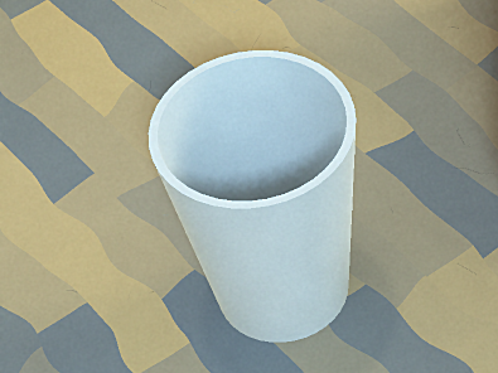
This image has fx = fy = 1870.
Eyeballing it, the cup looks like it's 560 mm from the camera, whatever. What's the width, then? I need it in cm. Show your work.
Distance from the camera ≈ 61.7 cm
Endpoints: (170, 196), (352, 196)
Apparent size = 352 − 170 = 182 px
True size = distance from the camera × apparent size ÷ focal length = 61.7 × 182 ÷ 1870 = 6.0 cm
